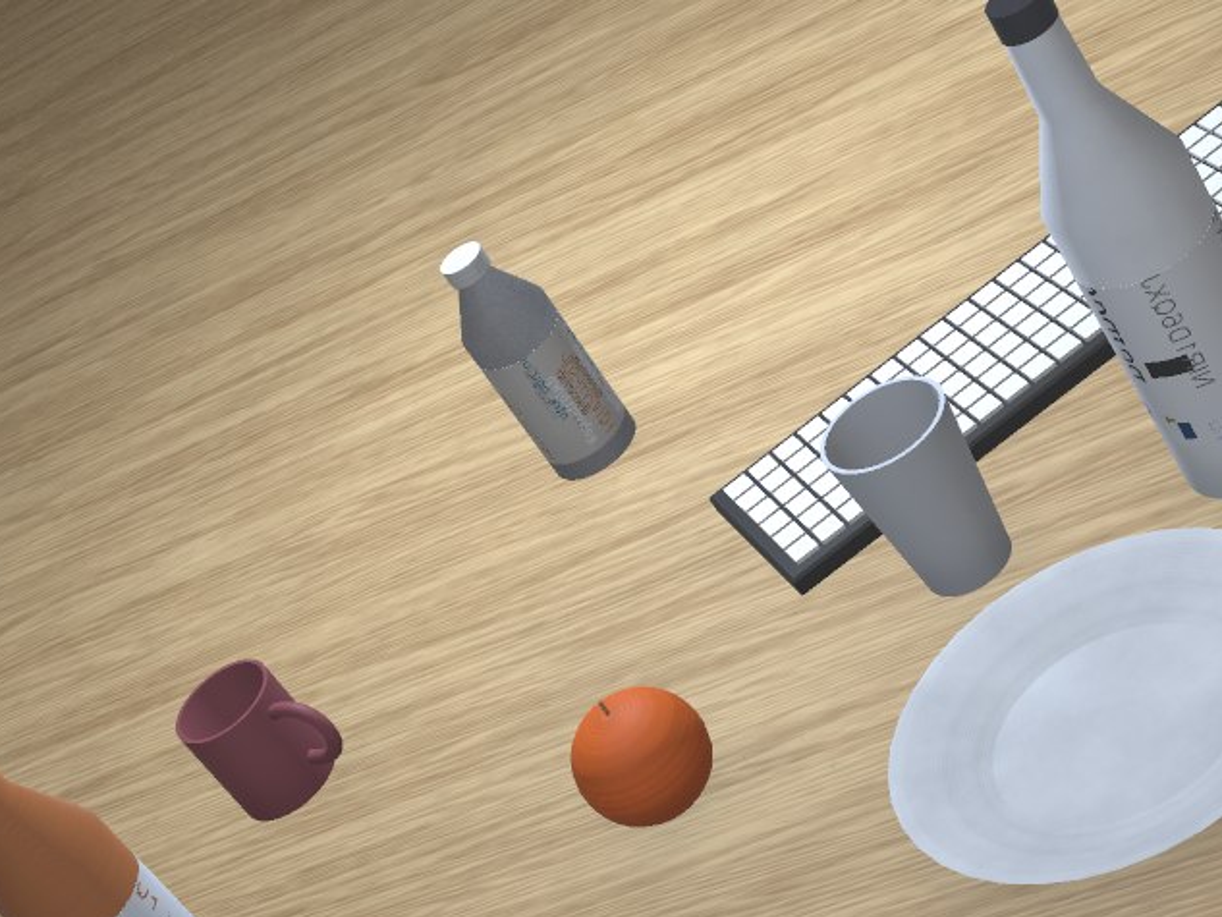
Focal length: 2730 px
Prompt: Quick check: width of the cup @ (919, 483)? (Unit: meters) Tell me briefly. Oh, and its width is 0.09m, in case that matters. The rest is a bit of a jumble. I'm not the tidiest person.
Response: 0.09m

